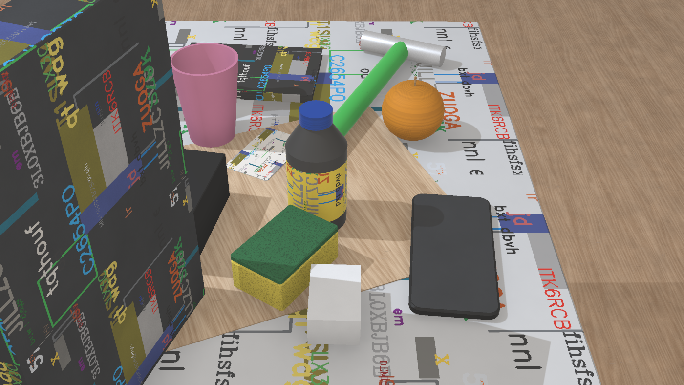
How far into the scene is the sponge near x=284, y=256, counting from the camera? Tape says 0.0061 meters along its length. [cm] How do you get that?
0.0061 meters can't be right, so I'll go by the picture.
True span ≈ 9.3 cm
Opposite edges: (246, 292), (321, 218)
Span in pixels = √((321 - 246)² + (292 - 218)²) = 105 px
Focal length ≈ 760 px
Distance = focal length × true span / span in pixels = 760 × 9.3 / 105 = 67.3 cm
